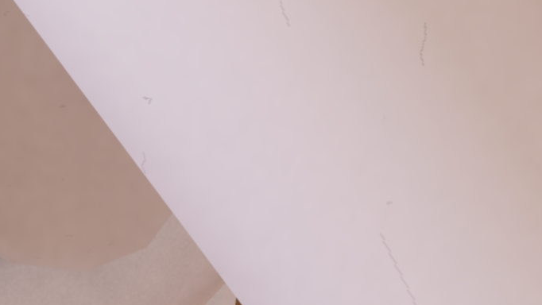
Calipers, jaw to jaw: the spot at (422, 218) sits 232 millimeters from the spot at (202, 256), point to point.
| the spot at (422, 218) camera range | 376 millimeters |
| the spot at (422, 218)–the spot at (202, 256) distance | 232 millimeters |
